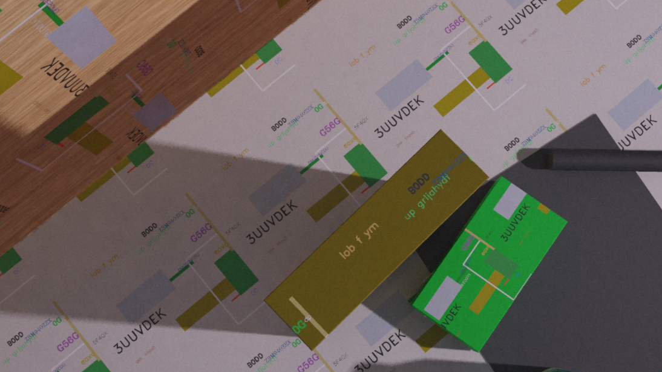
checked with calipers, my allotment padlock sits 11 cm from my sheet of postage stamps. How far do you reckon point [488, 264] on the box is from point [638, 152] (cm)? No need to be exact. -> Looks like 22 cm.
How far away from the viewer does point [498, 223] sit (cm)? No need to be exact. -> Somewhere near 95 cm.
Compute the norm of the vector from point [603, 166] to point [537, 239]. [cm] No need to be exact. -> They're about 12 cm apart.
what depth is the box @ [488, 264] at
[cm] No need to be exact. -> The camera is 95 cm from the box @ [488, 264].
